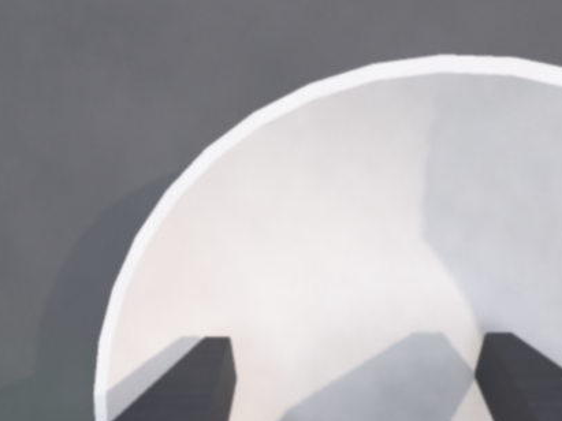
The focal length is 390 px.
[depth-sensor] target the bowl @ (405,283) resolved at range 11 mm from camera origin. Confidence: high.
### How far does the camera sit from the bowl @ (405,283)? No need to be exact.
About 11 cm, going by the photo. Is 11 mm a typo?

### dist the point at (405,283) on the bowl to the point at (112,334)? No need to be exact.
7 cm

